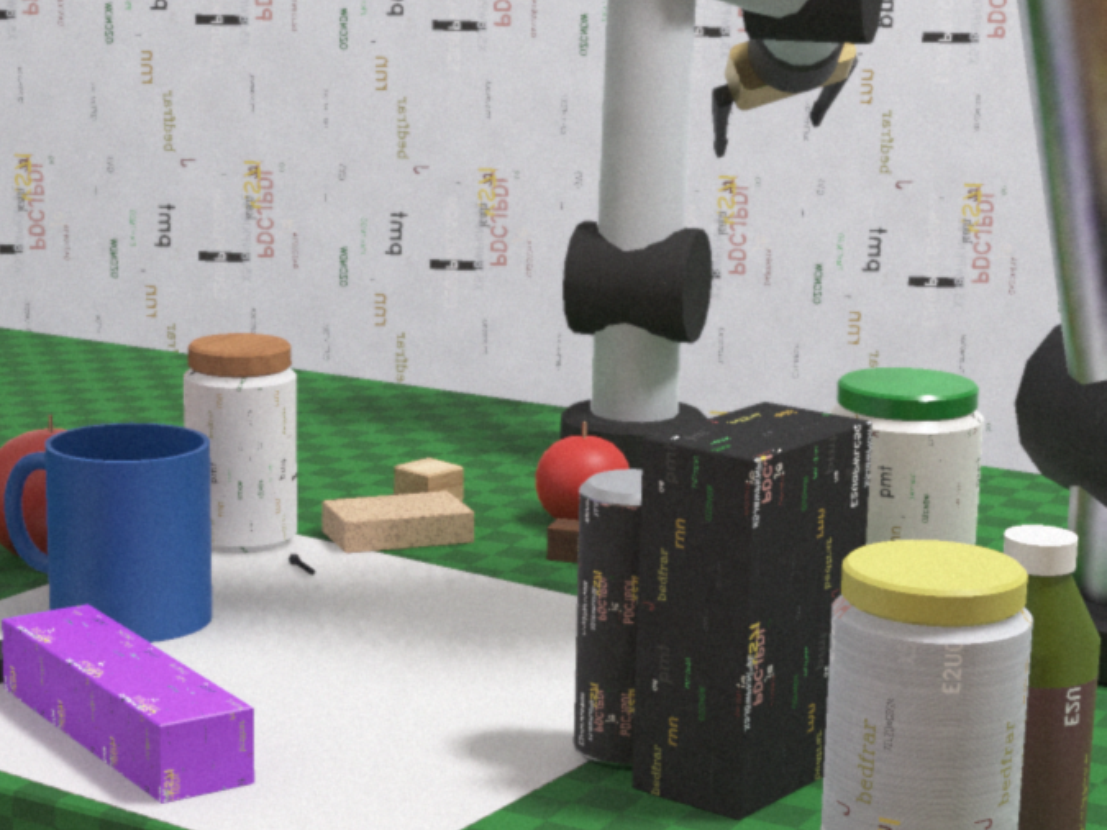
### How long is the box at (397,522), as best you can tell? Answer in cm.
9

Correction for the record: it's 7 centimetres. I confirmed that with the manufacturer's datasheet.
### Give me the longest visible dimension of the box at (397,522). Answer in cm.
7

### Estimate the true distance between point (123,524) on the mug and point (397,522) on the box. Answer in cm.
18

